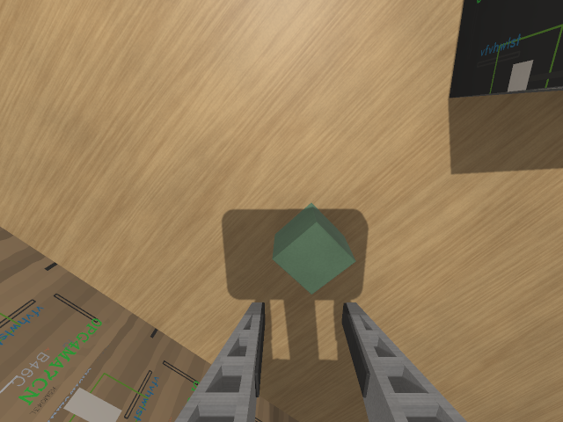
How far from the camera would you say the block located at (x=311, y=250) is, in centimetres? 10.8 centimetres
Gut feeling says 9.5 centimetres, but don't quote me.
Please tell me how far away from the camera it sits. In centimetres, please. 10.8 centimetres
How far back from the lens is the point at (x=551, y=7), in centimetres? 6.6 centimetres
